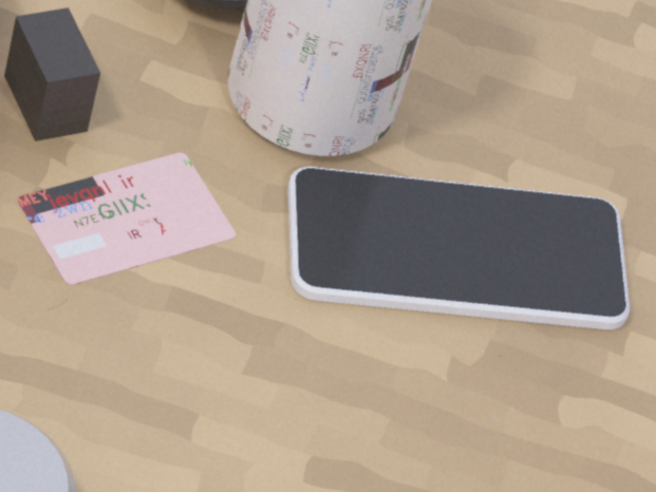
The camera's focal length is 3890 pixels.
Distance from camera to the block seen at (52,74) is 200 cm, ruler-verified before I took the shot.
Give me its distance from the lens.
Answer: 200 cm
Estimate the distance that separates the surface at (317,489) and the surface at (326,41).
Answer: 24 cm
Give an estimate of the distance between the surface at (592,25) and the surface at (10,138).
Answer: 35 cm
